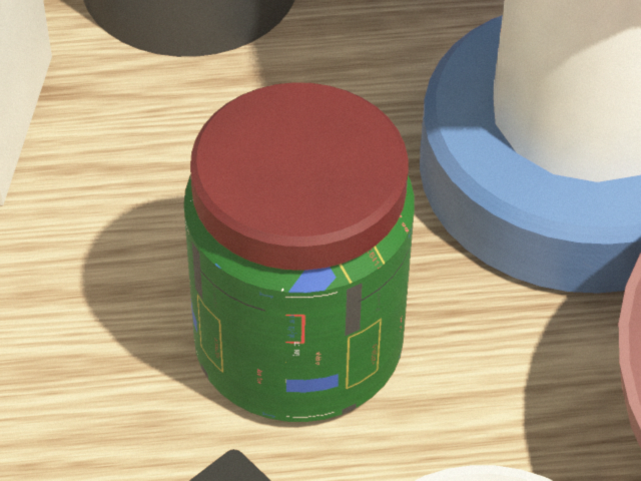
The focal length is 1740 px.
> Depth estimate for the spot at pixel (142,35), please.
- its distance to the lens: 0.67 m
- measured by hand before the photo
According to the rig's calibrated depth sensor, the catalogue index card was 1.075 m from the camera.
0.67 m
